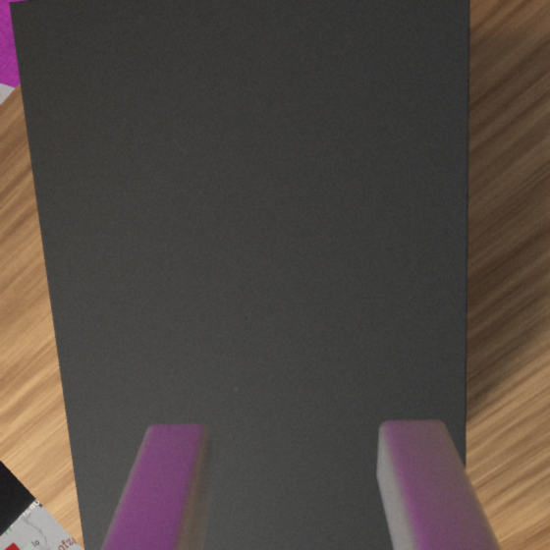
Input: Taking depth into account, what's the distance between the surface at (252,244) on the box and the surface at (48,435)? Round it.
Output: About 0.23 m.
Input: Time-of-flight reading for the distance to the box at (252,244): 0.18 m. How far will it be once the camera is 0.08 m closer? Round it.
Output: 0.1 m.
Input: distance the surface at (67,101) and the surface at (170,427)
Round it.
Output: About 0.15 m.
